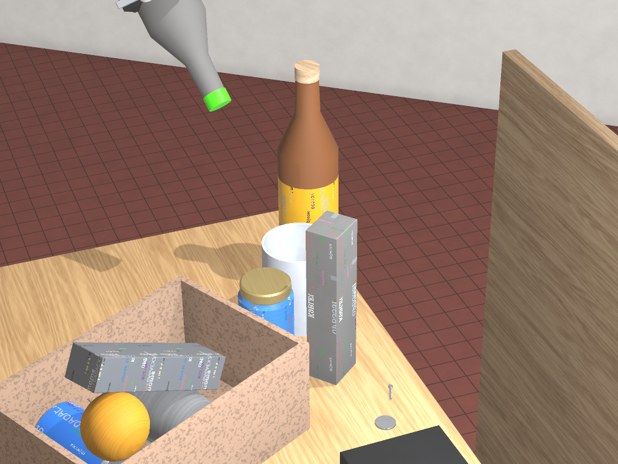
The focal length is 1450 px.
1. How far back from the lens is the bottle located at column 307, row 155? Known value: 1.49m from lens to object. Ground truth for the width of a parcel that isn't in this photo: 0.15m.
1.49m.
